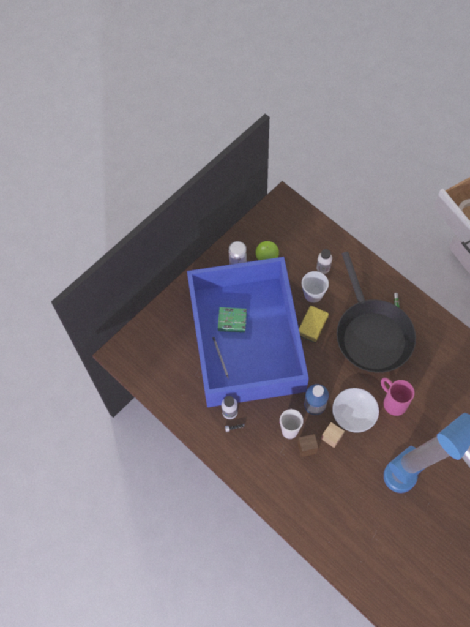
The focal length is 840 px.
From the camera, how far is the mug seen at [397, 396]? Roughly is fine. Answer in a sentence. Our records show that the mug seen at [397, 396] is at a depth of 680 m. It looks closer to 2.5 m, so I'd double-check that 680 m.
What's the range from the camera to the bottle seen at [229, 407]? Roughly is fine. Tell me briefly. About 2.4 m.
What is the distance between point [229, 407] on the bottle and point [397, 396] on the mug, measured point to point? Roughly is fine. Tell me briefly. Somewhere around 0.5 m.
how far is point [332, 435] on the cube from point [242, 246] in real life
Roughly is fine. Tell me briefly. Straight line: 0.6 m.
